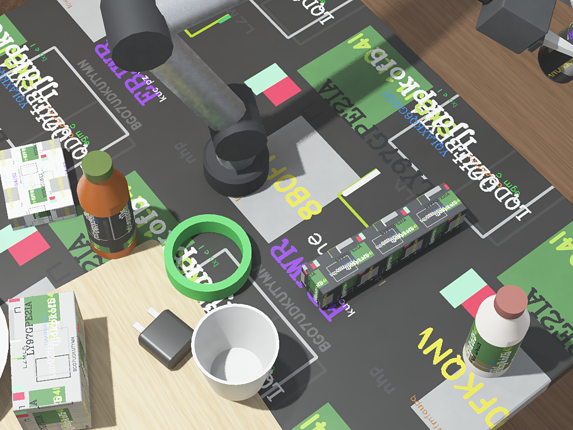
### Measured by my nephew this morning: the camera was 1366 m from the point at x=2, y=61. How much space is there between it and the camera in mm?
1366 m can't be right. It looks like about 1366mm.

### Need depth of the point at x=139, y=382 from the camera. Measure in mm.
Somewhere near 1163mm.

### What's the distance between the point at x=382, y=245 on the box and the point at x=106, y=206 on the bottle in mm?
The distance is about 294mm.

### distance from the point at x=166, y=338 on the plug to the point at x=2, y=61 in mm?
The distance is about 431mm.

